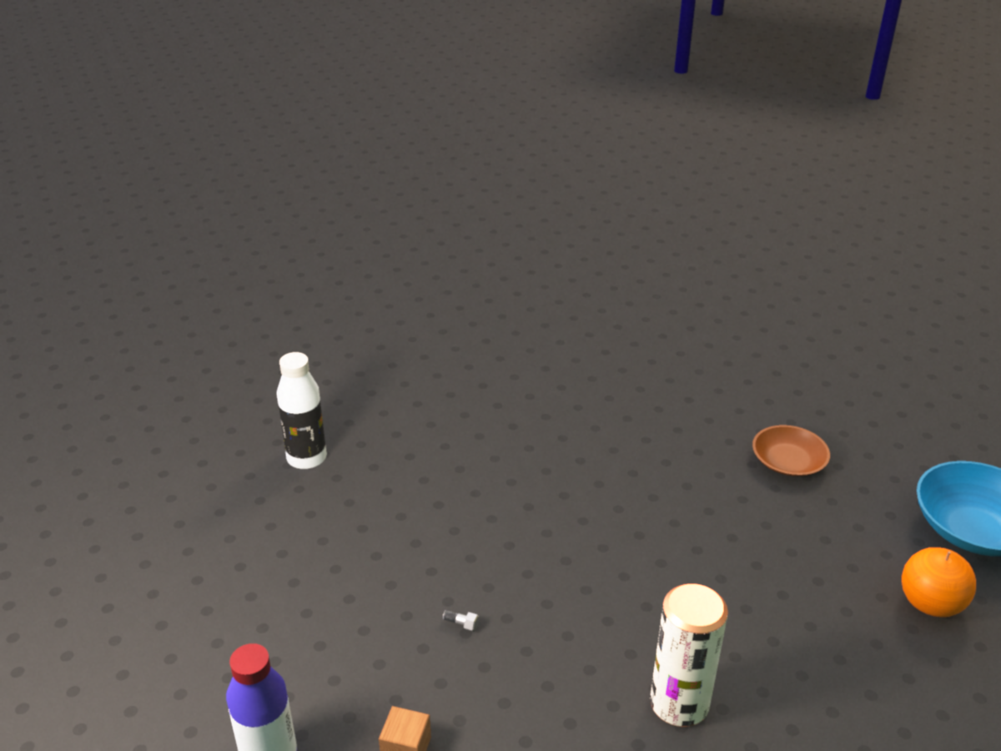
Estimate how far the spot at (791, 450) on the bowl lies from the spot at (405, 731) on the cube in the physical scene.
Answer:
581 mm
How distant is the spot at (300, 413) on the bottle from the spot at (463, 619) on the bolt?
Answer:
303 mm
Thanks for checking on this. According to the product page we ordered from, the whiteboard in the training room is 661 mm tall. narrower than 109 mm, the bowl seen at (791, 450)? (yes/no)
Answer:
yes
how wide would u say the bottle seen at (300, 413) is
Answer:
45 mm
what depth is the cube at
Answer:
916 mm
